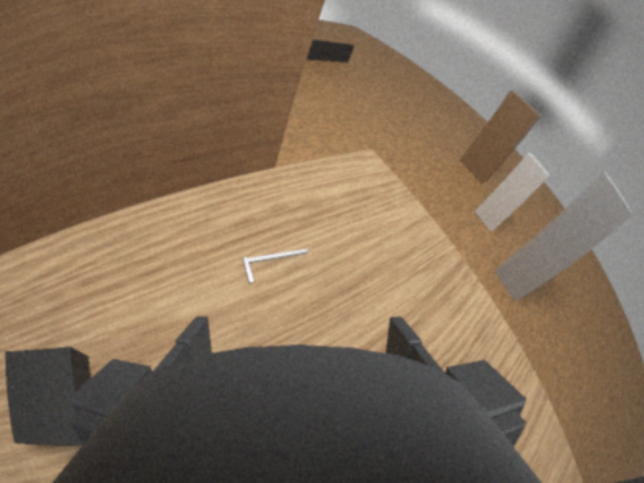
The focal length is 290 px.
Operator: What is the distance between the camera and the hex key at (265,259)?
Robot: 30.7 centimeters
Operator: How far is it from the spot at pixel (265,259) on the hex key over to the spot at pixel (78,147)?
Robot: 46.8 centimeters
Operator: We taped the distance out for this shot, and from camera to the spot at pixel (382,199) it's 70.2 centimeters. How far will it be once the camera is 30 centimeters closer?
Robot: 40.2 centimeters
